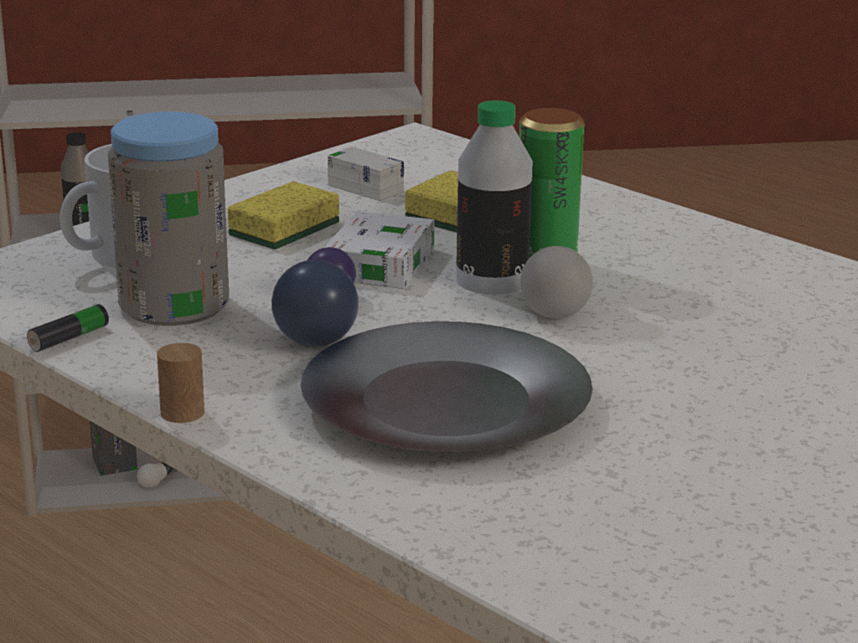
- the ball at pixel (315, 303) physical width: 0.06 m
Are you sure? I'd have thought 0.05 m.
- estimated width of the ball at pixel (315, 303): 0.06 m
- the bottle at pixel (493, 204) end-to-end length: 0.16 m
